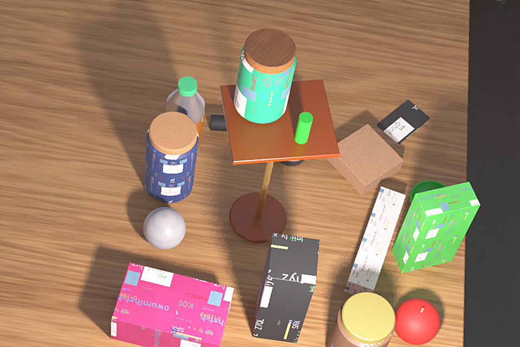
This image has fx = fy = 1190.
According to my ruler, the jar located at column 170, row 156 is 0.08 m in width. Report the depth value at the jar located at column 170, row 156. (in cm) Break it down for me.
True span ≈ 8.0 cm, as given
Opposite edges: (145, 155), (196, 158)
Span in pixels = √((196 − 145)² + (158 − 155)²) = 51 px
Distance = focal length × true span ÷ span in pixels = 1190 × 8.0 ÷ 51 = 186.7 cm
